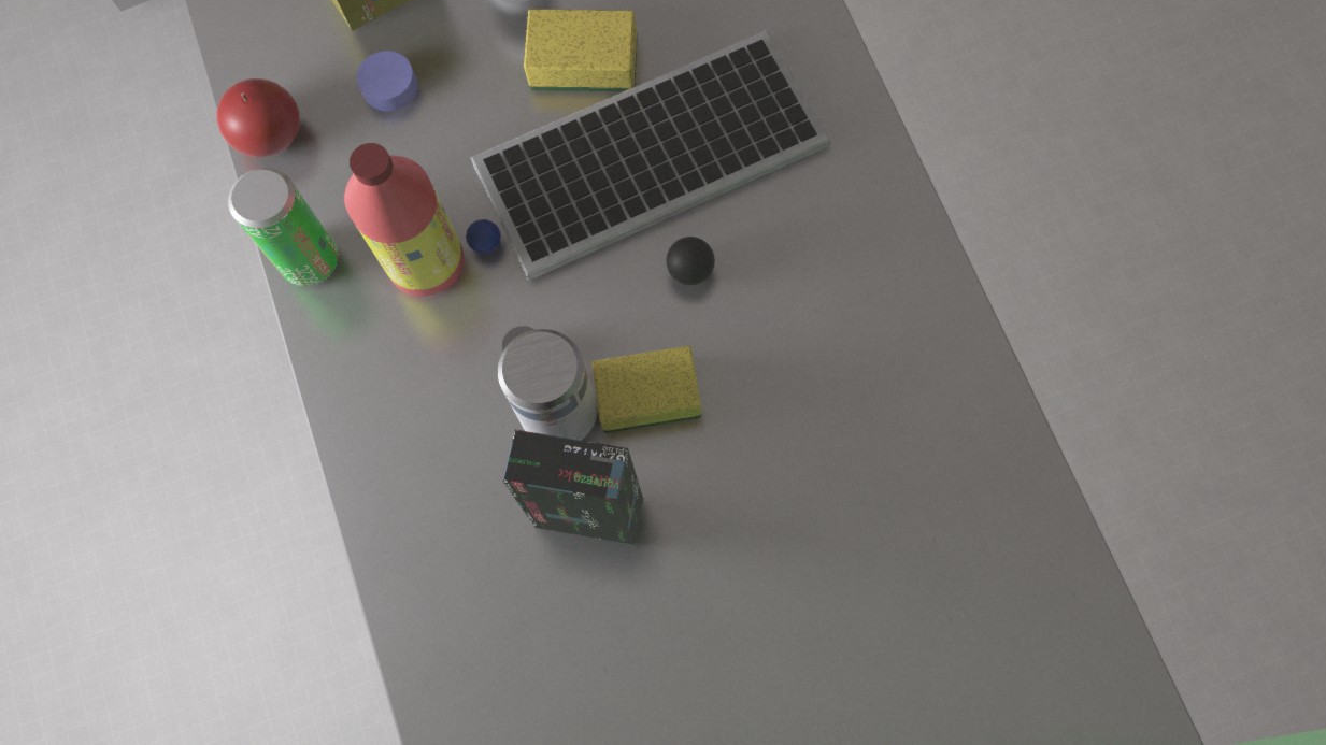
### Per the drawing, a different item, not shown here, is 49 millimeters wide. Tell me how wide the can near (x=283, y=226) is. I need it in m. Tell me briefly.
Approximately 0.051 m.

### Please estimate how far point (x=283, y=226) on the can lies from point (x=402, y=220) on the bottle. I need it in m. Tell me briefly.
It's about 0.104 m.

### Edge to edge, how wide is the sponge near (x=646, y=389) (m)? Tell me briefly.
Just about 0.085 m.

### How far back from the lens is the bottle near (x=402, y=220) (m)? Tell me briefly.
About 1.08 m.

